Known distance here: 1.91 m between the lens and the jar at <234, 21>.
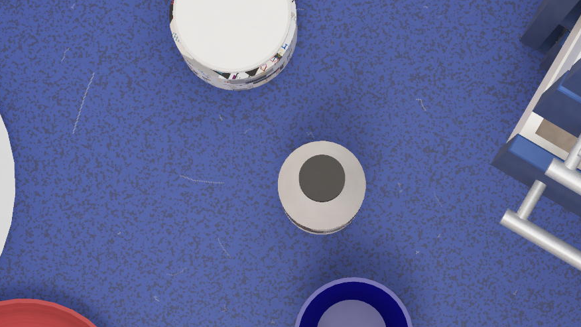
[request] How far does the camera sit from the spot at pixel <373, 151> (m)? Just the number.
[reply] 2.03
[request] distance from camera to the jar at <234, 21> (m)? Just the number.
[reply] 1.91
